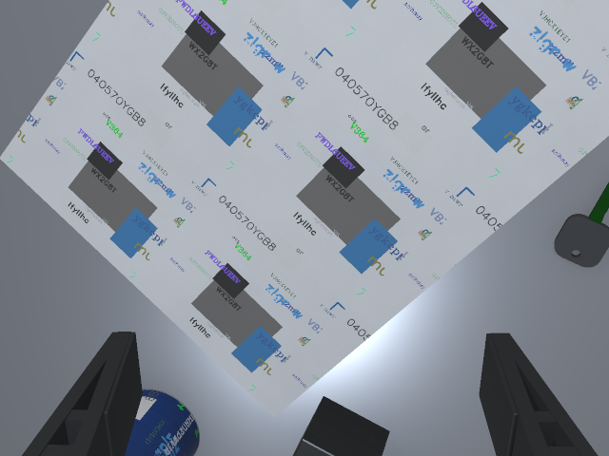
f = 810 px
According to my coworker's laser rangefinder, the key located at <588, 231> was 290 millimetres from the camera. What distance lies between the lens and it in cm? 29 centimeters.
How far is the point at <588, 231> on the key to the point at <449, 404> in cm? 9.6 centimeters.
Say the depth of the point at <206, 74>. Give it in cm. 31.4 centimeters.
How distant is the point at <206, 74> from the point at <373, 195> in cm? 8 centimeters.
